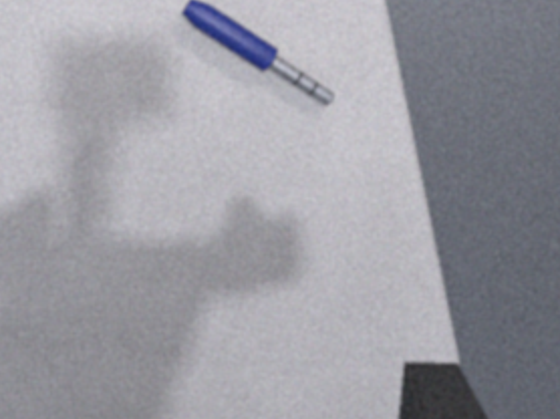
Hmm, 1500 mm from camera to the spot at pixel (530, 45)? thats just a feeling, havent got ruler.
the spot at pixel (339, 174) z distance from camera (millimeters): 370
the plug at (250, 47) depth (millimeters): 331
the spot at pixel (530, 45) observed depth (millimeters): 1171
